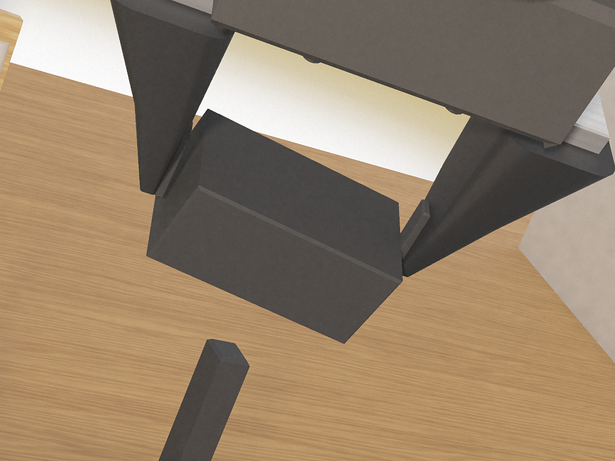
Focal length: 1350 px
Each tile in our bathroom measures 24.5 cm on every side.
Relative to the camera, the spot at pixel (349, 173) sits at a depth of 531.2 cm.
